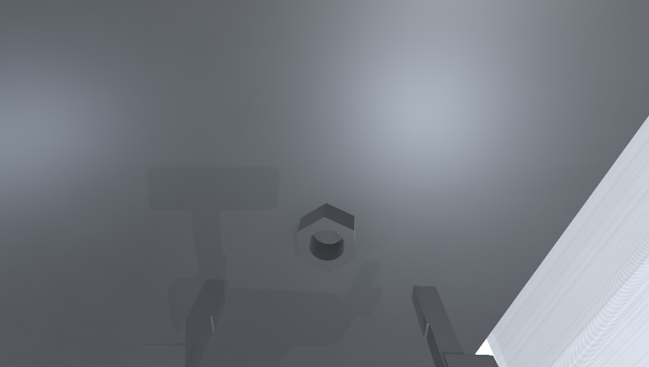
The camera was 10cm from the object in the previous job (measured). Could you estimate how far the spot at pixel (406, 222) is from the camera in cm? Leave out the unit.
24
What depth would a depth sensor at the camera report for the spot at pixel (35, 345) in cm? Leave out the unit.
32
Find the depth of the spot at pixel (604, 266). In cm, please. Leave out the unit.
58
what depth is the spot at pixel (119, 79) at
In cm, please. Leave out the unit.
21
